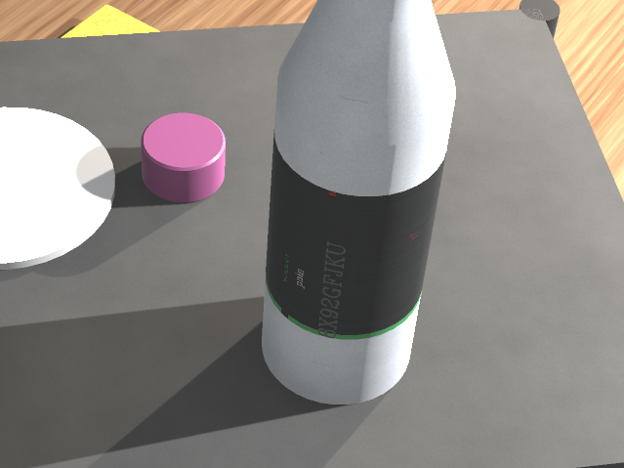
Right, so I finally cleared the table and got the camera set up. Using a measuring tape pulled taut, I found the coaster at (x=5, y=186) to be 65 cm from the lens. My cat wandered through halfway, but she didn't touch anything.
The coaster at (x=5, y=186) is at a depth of 65 cm.
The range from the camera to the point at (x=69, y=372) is 59 cm.
